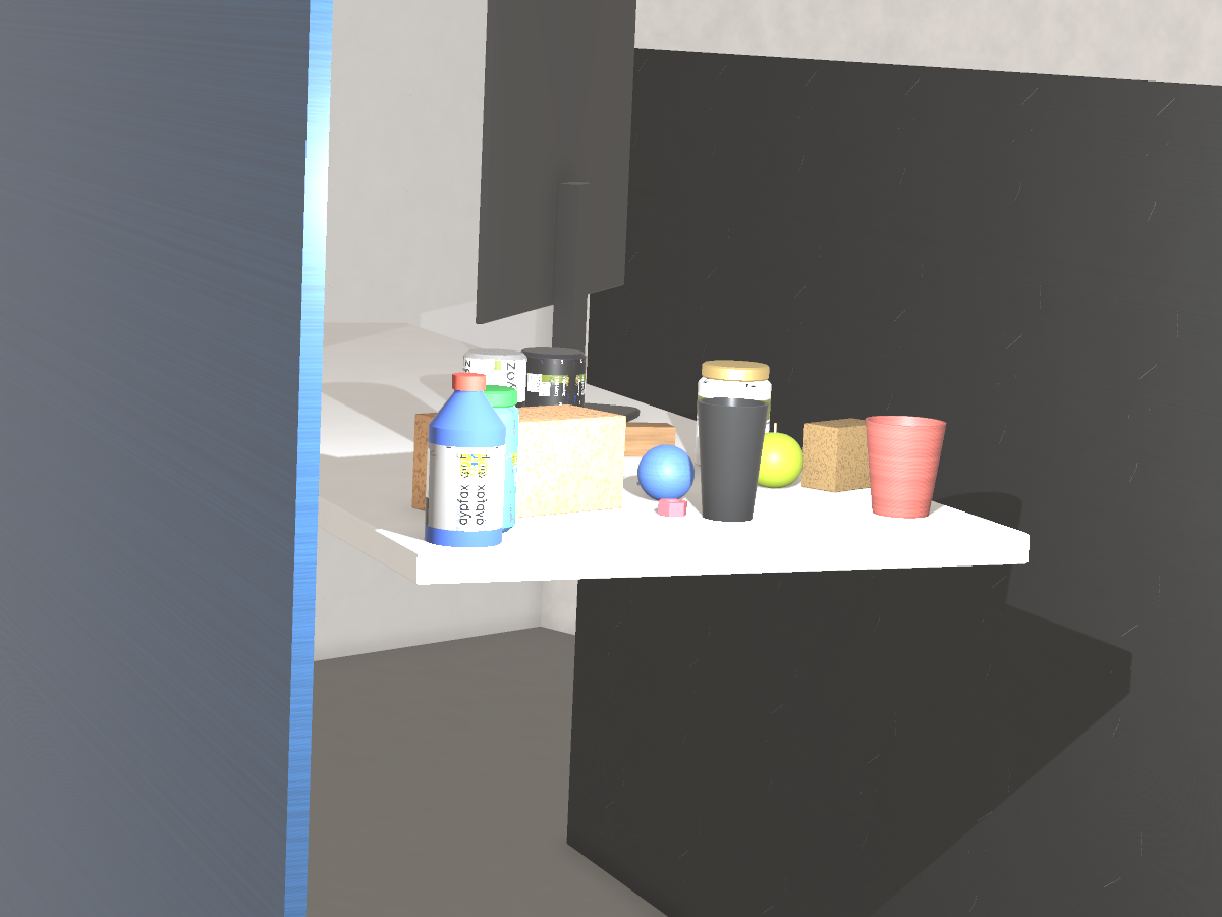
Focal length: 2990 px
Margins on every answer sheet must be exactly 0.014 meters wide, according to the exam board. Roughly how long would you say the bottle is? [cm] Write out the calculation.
Depth ≈ 266.4 cm
Edge pixels: (462, 547), (469, 373)
Size in the image = √((469 - 462)² + (547 - 373)²) = 174 px
Physical size = depth · size in the image / focal length = 266.4 · 174 / 2990 = 15.5 cm
